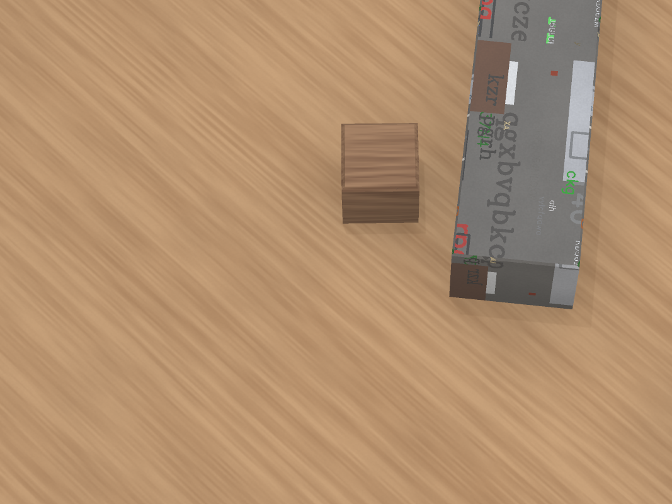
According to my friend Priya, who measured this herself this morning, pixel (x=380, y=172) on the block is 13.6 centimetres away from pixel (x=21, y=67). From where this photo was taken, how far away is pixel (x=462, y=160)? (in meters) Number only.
0.743
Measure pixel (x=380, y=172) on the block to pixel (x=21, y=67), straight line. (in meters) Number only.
0.136
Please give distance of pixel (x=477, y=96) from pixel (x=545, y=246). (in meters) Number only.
0.057
